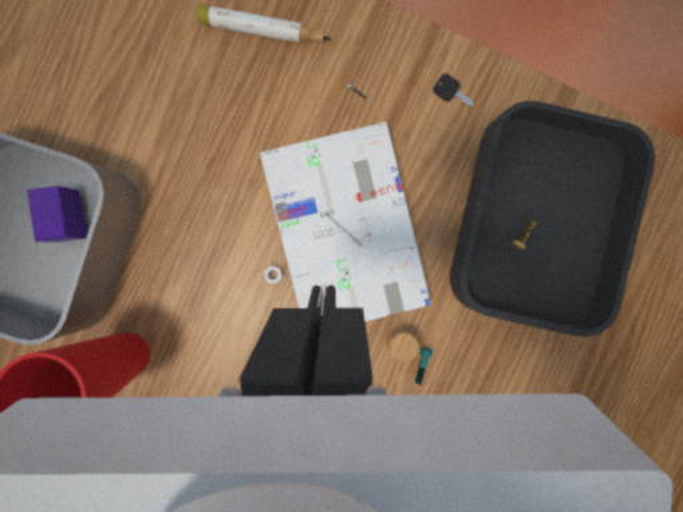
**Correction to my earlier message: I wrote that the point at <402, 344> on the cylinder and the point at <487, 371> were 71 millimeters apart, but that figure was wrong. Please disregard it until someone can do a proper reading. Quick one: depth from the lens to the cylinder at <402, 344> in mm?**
About 321 millimeters

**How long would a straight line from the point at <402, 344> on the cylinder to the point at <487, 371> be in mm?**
About 105 millimeters

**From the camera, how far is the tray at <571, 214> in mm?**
About 342 millimeters

